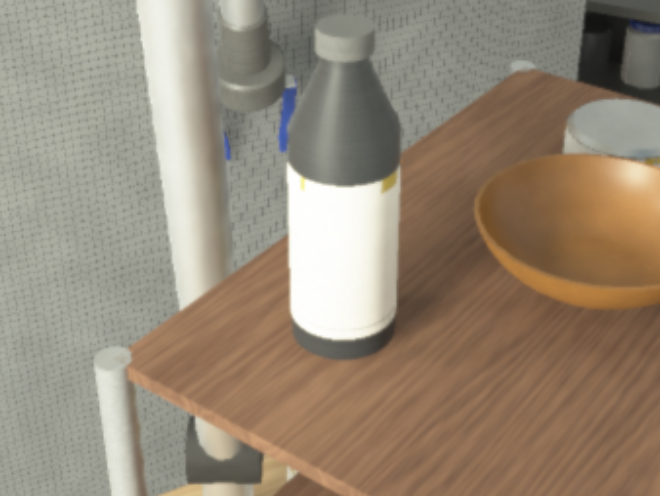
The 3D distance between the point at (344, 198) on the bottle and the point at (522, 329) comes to 15 centimetres.
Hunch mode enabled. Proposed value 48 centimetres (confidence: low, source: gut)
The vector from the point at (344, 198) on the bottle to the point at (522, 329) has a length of 15 centimetres.
